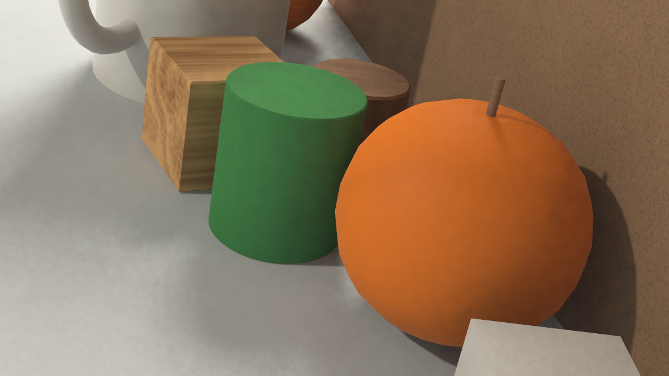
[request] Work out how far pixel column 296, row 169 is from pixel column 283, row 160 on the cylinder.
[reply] 0.4 centimetres
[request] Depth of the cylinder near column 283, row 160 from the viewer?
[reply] 25 centimetres
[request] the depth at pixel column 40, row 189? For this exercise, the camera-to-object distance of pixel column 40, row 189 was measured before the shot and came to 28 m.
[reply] About 28 centimetres, going by the photo. Is 28 m a typo?
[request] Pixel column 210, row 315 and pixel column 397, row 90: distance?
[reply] 11.3 centimetres
